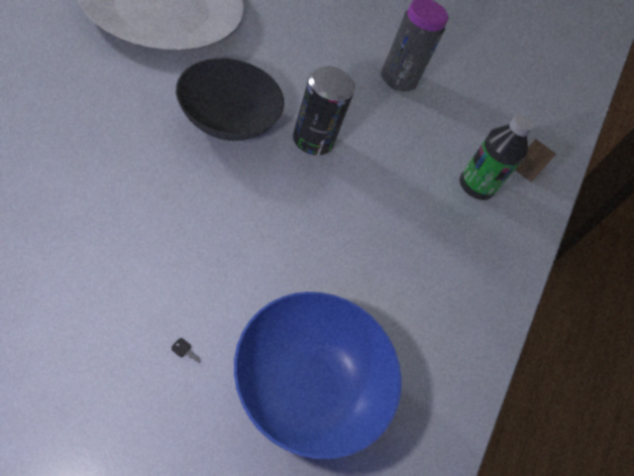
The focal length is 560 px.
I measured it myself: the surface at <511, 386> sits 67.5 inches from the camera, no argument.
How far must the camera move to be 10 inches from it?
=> That comes to 57.5 inches.
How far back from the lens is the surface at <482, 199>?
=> That's 34.9 inches.
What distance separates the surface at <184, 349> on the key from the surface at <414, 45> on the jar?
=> Straight line: 23.3 inches.
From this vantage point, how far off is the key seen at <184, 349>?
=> The camera is 25.3 inches from the key seen at <184, 349>.
